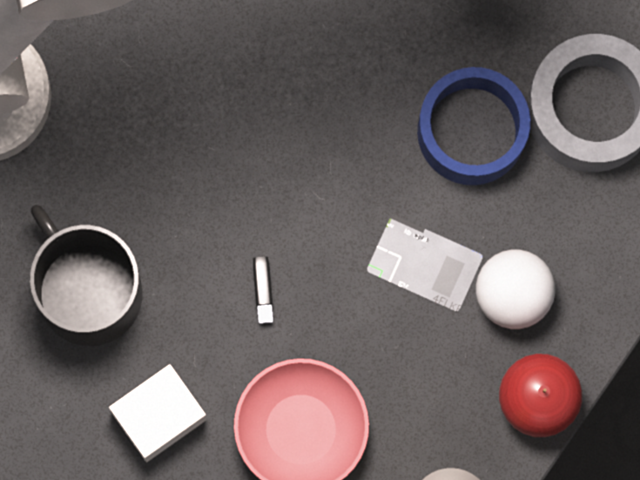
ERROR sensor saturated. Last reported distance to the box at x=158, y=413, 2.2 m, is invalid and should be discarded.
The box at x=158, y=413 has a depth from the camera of 2.61 m.
